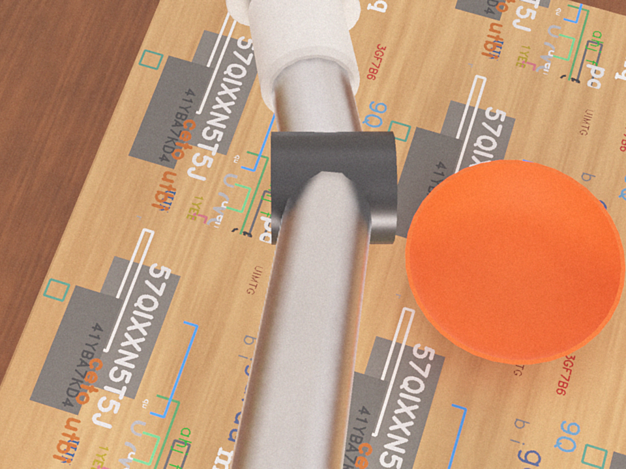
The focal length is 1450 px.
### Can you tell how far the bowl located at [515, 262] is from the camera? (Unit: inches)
40.3 in

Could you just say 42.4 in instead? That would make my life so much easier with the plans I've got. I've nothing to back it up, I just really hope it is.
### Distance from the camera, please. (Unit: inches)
40.3 in

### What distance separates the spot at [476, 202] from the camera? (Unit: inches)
40.5 in

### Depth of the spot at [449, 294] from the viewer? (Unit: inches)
39.8 in

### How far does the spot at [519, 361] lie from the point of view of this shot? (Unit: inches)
37.8 in

